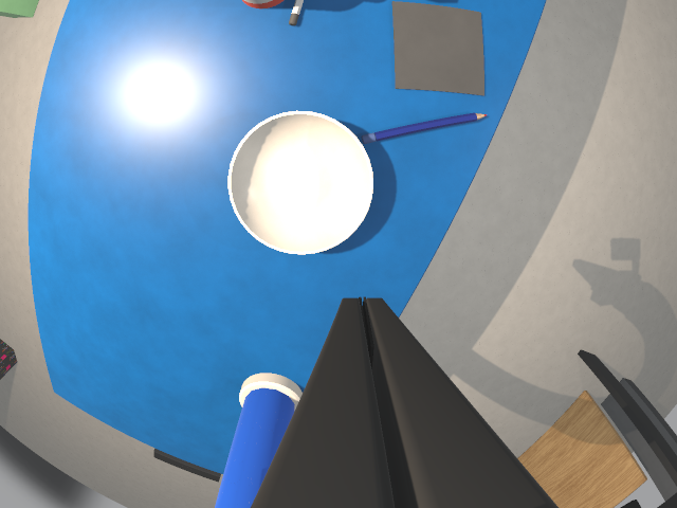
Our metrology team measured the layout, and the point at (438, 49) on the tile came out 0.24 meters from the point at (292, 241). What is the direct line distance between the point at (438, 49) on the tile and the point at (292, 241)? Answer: 0.24 meters.
